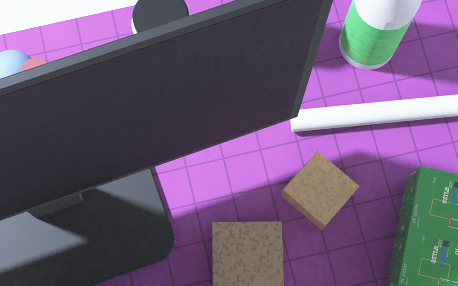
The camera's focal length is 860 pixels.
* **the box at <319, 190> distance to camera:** 36.6 in
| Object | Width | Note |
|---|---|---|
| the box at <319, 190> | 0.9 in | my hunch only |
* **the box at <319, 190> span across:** 2.4 in
